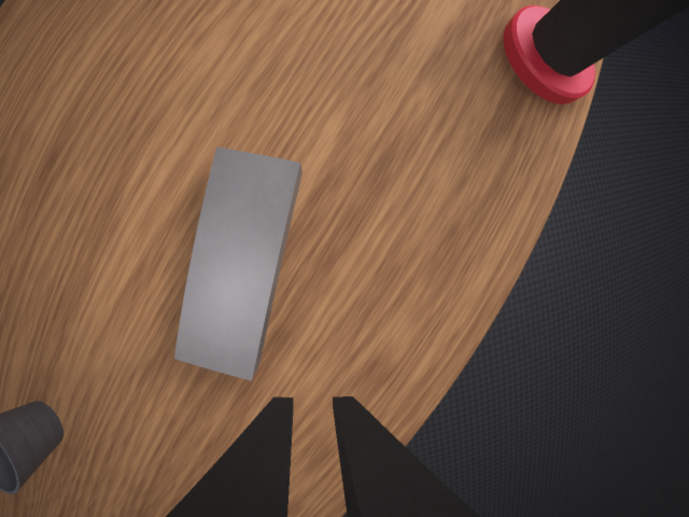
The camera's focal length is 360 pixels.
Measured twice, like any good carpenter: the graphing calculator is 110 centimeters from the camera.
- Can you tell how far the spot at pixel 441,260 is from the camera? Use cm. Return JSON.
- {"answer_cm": 25}
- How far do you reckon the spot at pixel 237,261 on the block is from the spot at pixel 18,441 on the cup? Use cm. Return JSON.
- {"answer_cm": 23.8}
